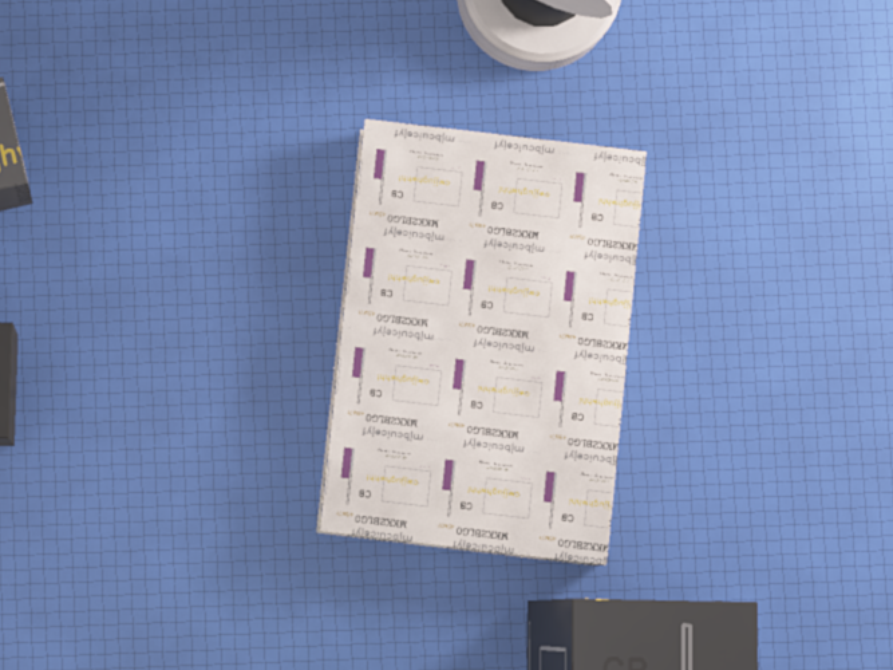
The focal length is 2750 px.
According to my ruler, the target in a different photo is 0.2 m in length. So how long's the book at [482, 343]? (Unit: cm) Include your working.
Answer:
Distance from the camera ≈ 155.7 cm
Edge pixels: (461, 548), (506, 135)
Apparent size = √((506 − 461)² + (548 − 135)²) = 415 px
Real size = distance from the camera × apparent size / focal length = 155.7 × 415 / 2750 = 23.5 cm
